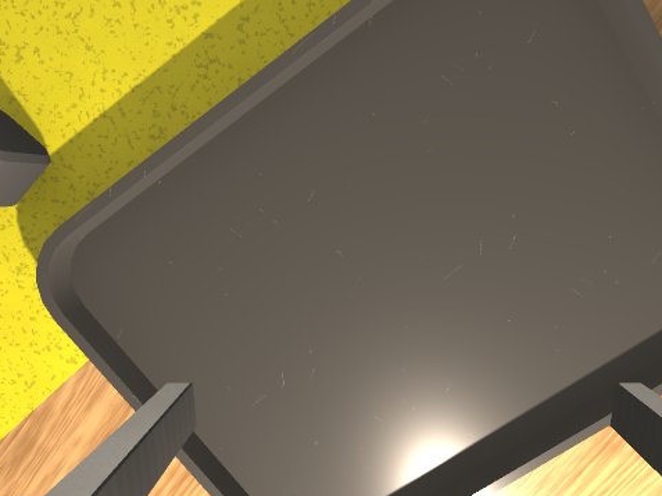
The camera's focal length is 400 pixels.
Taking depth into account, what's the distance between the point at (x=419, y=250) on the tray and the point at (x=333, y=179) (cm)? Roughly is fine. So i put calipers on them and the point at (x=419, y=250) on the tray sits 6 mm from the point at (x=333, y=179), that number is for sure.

Roughly 6 centimeters. The 6 mm figure must have the wrong number or unit.

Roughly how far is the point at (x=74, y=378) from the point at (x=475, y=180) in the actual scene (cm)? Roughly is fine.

around 25 centimeters

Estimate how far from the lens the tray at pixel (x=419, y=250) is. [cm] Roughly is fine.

around 21 centimeters

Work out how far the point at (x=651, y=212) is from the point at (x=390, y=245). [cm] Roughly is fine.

around 14 centimeters

